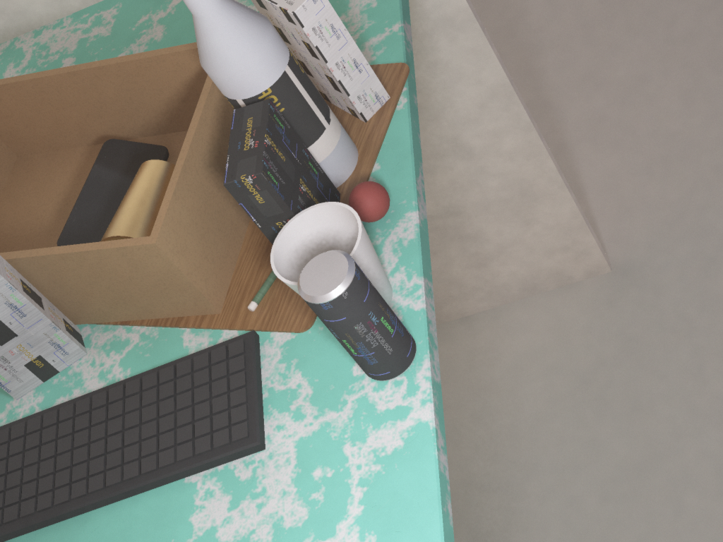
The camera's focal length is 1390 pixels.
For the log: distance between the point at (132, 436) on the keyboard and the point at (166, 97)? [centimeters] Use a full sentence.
The vector from the point at (132, 436) on the keyboard to the point at (166, 97) has a length of 40.2 centimetres.
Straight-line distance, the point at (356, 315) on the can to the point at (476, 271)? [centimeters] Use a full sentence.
The 3D distance between the point at (356, 315) on the can and the point at (476, 271) comes to 111.8 centimetres.
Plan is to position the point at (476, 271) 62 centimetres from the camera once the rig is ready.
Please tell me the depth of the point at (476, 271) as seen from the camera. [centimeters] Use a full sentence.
Seen from the camera, the point at (476, 271) lies at a depth of 225.6 centimetres.
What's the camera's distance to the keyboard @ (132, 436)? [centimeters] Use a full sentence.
The distance between the lens and the keyboard @ (132, 436) is 130.4 centimetres.
